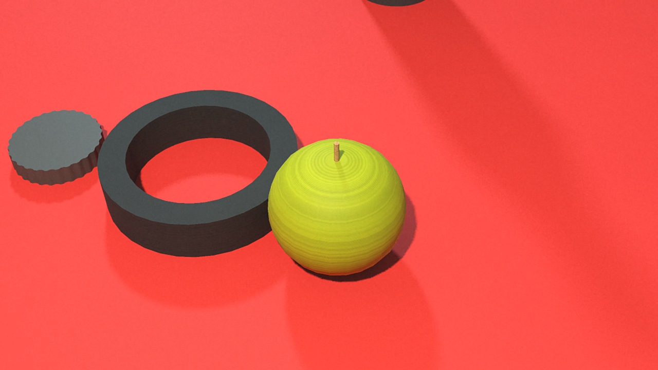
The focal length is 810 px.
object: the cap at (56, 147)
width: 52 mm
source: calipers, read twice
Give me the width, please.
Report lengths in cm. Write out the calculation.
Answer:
Real size = 5.2 cm, as given
So the width is 5.2 cm.
